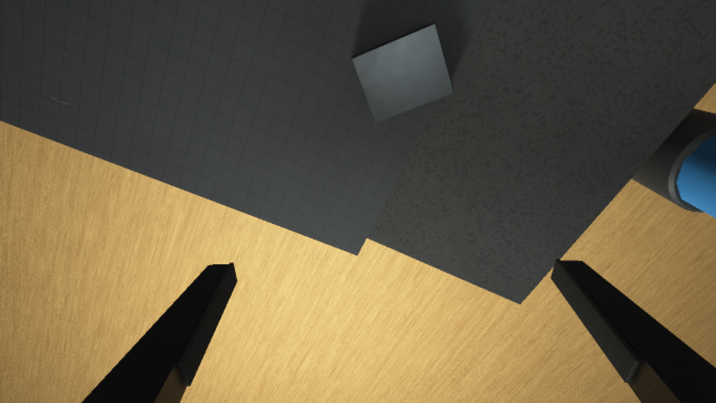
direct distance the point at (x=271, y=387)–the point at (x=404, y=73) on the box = 1.763 m.
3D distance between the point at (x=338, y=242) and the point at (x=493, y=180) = 0.176 m.
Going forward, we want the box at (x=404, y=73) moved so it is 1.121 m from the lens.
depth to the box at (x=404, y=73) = 0.305 m.
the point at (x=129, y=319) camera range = 1.544 m.
